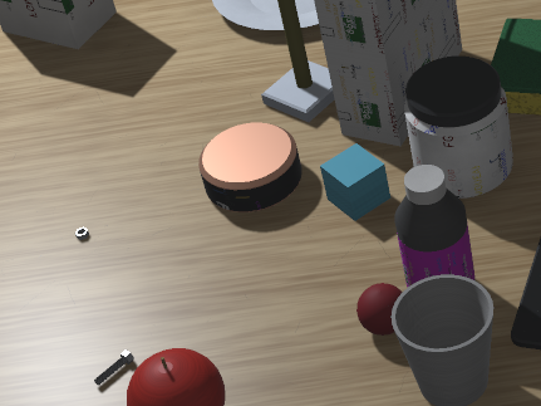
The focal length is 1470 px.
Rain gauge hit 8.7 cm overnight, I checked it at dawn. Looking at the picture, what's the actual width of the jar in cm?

8.3 cm

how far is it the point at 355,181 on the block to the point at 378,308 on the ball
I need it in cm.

14.1 cm

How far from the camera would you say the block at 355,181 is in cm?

121.7 cm

